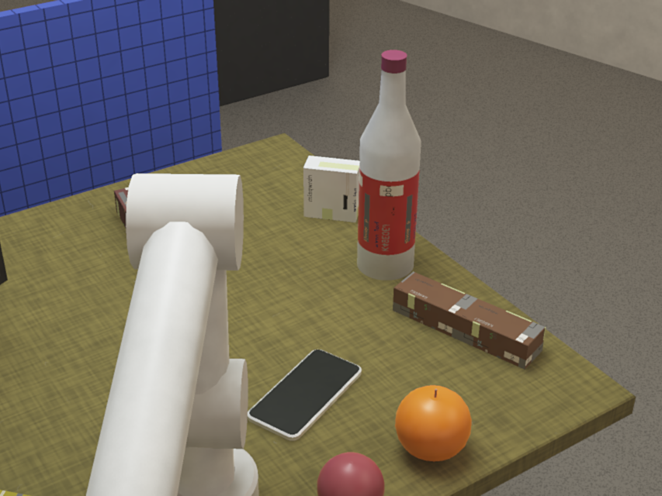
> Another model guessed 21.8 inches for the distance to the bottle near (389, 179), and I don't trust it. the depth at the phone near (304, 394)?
46.4 inches.
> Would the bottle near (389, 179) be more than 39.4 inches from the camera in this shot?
Yep.
